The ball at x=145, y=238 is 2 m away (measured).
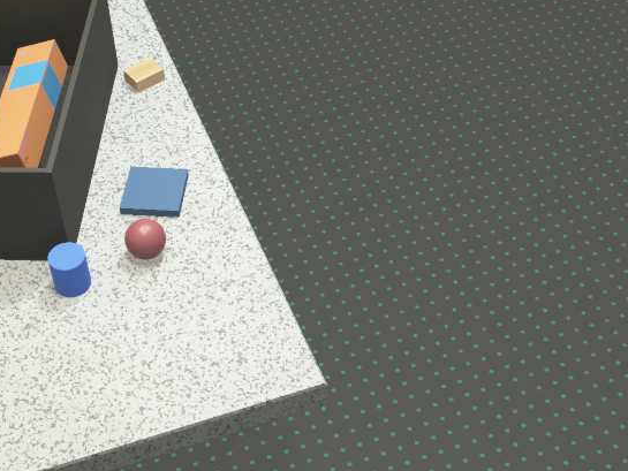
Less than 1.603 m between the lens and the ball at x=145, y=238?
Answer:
no
